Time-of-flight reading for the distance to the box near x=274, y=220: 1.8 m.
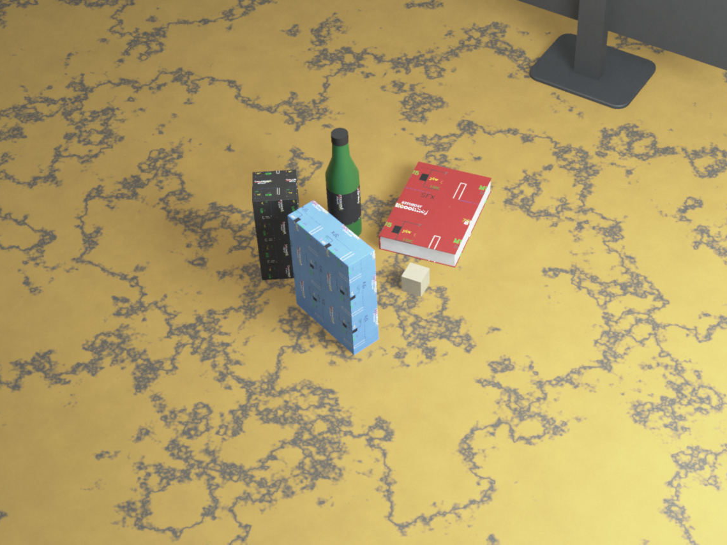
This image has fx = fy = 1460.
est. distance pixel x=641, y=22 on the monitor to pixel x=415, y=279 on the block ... 0.5 m
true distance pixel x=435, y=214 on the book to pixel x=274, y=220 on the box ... 0.2 m
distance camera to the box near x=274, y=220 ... 1.8 m
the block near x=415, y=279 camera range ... 1.8 m
